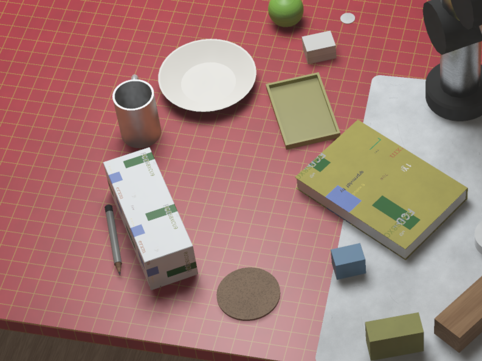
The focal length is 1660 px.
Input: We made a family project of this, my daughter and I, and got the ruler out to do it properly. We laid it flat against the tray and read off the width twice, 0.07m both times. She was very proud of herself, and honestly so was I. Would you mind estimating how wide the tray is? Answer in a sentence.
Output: No need to estimate: it's 0.07m.
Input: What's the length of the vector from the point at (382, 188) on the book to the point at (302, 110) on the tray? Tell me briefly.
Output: Straight line: 0.17m.
